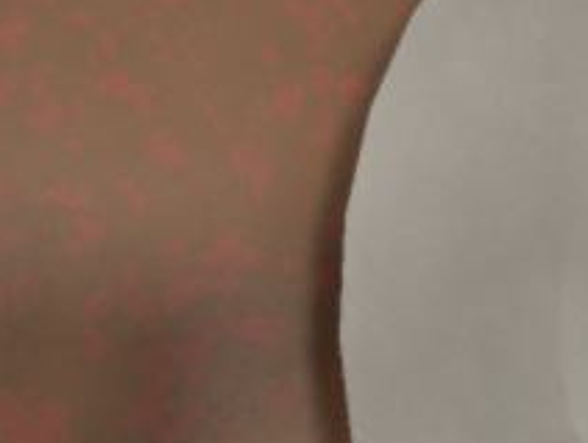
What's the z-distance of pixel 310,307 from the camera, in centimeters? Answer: 16.7 centimeters
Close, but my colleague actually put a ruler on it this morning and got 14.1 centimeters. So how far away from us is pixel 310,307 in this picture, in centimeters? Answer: 14.1 centimeters
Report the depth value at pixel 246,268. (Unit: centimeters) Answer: 14 centimeters
